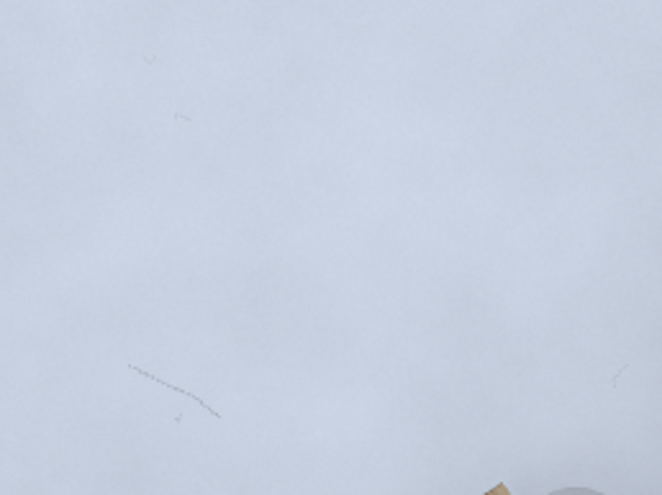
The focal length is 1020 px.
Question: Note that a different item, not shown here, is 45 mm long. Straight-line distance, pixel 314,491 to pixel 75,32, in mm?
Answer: 109 mm

